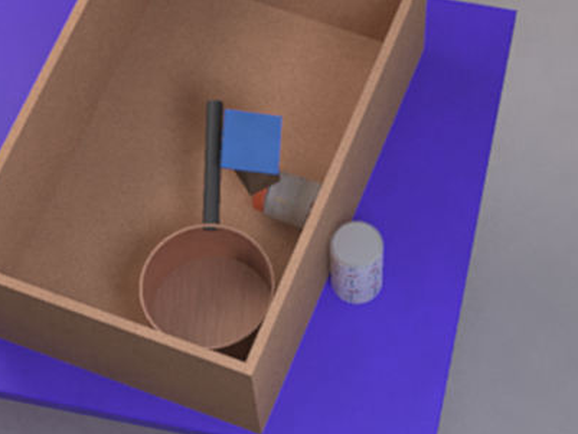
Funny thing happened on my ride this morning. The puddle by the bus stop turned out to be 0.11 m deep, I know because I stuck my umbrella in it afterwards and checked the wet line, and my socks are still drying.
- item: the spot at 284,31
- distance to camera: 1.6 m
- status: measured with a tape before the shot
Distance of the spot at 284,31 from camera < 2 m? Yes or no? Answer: Yes.
